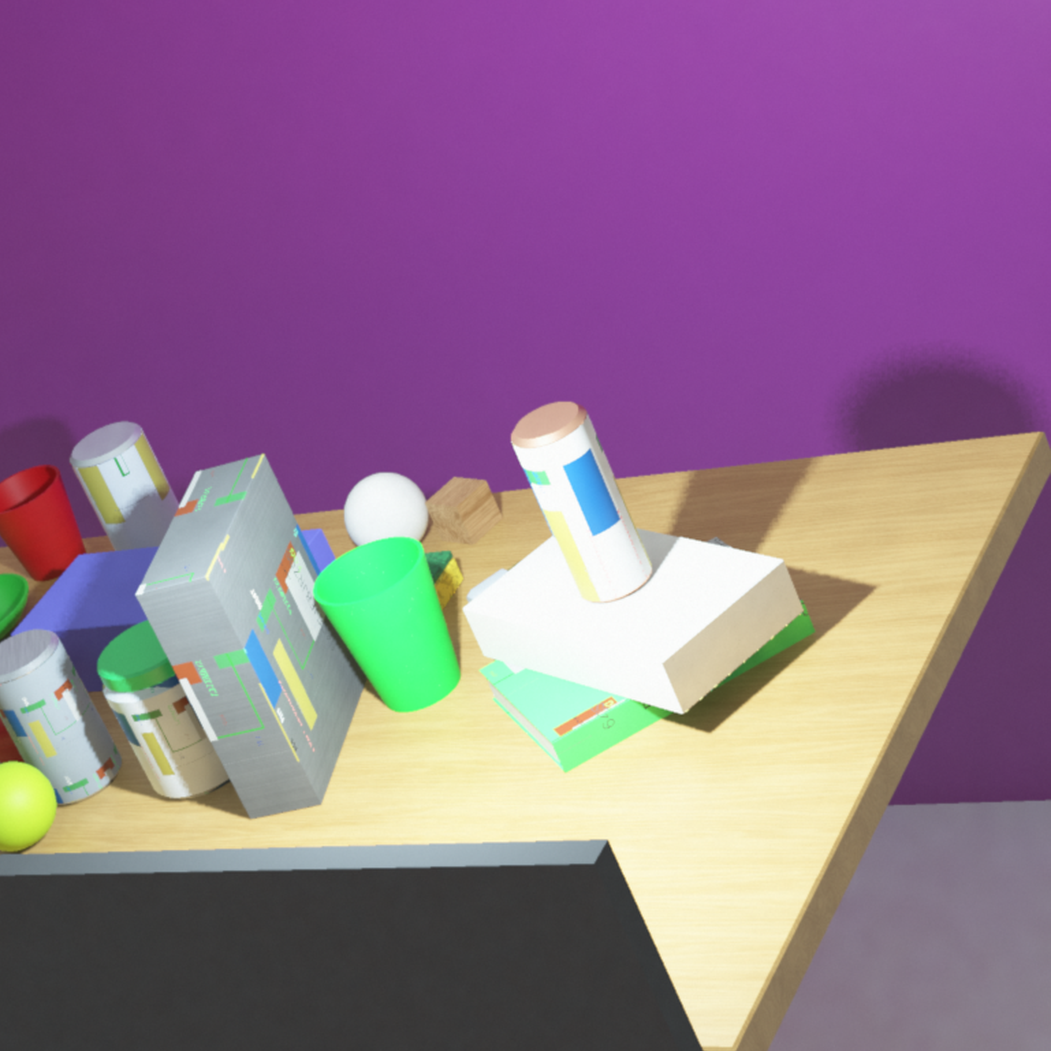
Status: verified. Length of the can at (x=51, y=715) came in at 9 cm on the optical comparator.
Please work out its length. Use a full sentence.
Along its longest axis, the can at (x=51, y=715) measures 9 cm.

